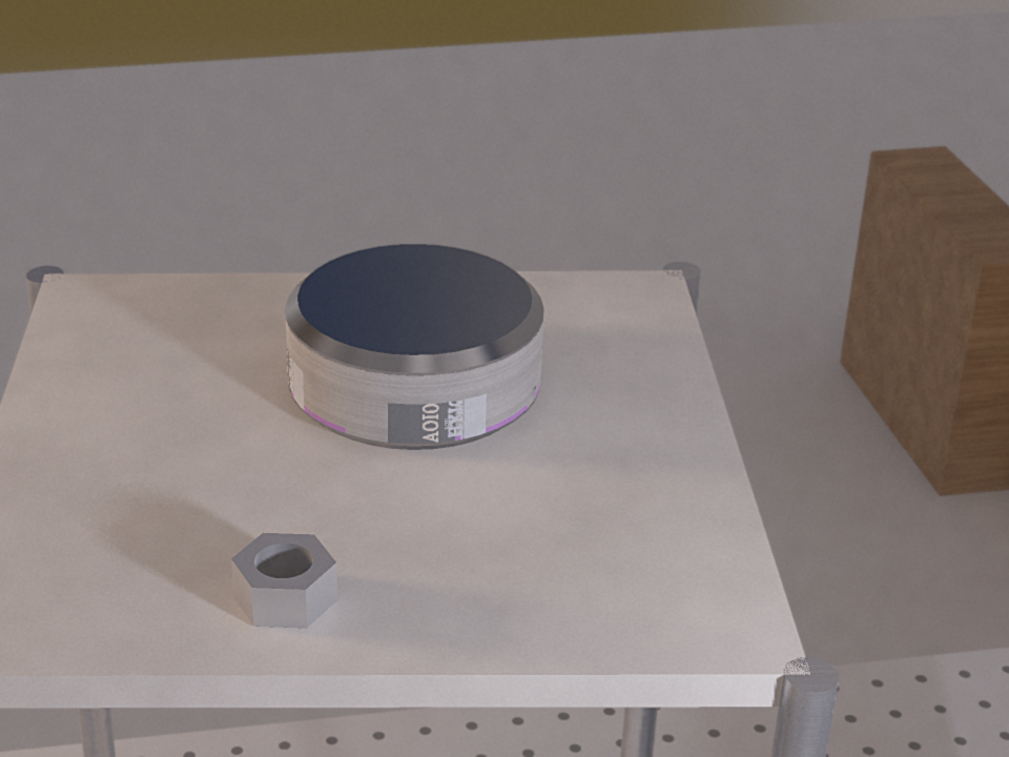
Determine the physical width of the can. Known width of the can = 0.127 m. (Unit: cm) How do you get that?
True size: about 12.7 cm, as given
There's nothing to calculate: the width is 12.7 cm.
